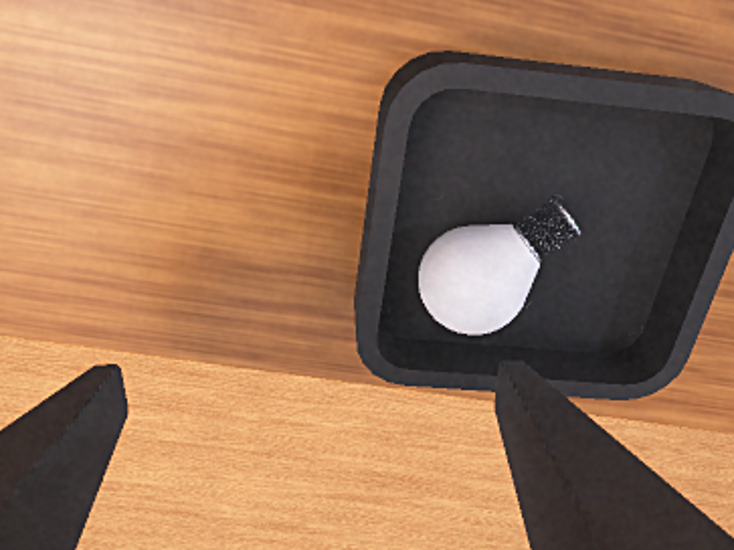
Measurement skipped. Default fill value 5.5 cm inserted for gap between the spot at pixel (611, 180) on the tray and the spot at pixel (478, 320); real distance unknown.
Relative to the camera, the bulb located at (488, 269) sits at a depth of 14.1 cm.
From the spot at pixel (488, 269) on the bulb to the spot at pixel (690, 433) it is 134.3 cm.
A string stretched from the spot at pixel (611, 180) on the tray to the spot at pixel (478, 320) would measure 5.3 cm.
